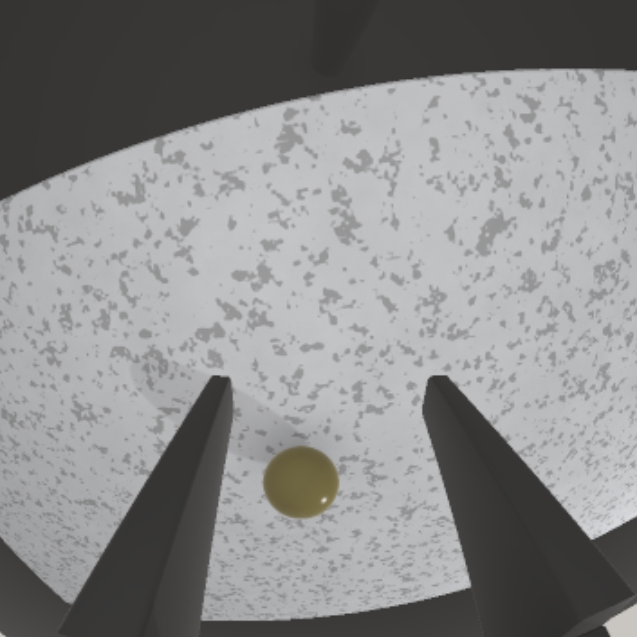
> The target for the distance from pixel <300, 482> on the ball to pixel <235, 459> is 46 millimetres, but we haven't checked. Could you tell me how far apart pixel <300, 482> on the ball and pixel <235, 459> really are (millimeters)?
89 millimetres.
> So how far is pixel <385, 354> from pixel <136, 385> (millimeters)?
217 millimetres.
